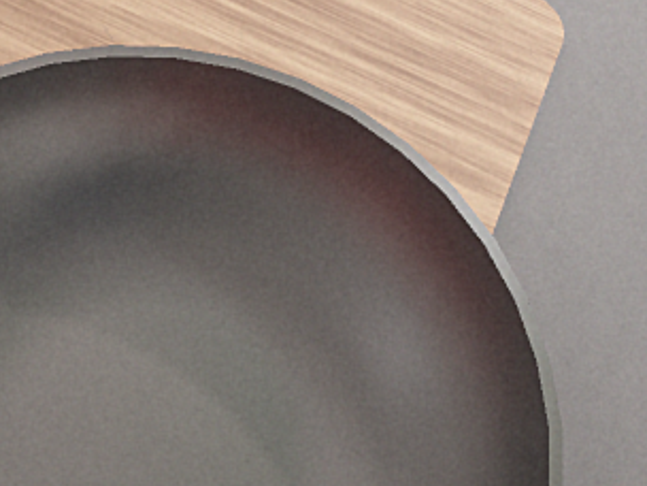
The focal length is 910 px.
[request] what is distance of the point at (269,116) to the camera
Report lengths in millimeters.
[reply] Roughly 221 mm
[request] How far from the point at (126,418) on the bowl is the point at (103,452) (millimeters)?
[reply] Roughly 10 mm
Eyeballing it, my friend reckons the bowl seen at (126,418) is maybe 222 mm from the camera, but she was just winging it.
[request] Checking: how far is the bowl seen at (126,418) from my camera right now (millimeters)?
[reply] Roughly 208 mm
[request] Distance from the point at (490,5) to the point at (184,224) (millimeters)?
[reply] Roughly 125 mm
